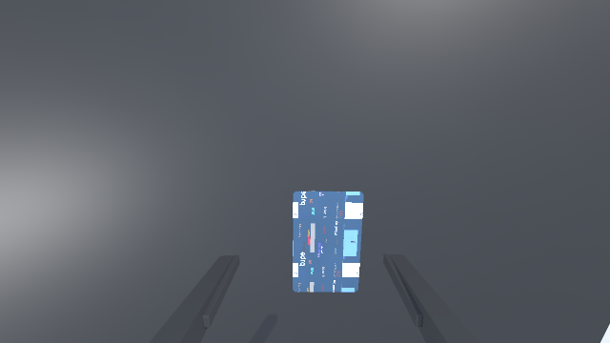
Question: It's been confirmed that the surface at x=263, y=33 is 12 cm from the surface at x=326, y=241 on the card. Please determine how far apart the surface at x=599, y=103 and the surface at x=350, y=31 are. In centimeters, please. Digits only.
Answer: 14.3

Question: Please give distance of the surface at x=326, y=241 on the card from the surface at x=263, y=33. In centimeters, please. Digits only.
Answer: 12

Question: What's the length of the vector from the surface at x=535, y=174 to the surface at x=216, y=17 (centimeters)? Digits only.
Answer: 19.6

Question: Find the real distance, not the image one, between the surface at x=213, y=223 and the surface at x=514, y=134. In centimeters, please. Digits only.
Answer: 17.9

